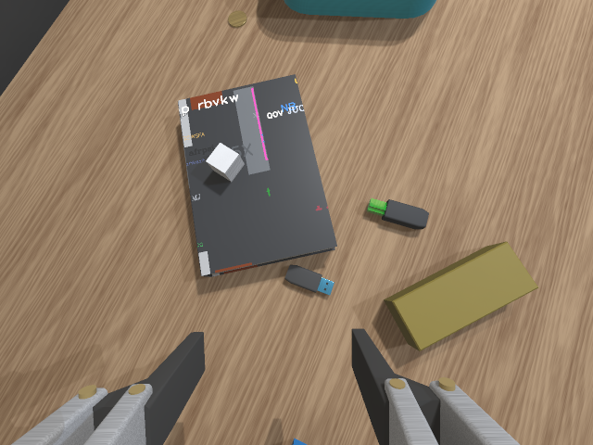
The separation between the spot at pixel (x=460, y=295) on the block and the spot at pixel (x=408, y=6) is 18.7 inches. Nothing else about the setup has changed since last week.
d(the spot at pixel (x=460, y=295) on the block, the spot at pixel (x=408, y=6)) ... 18.7 inches.
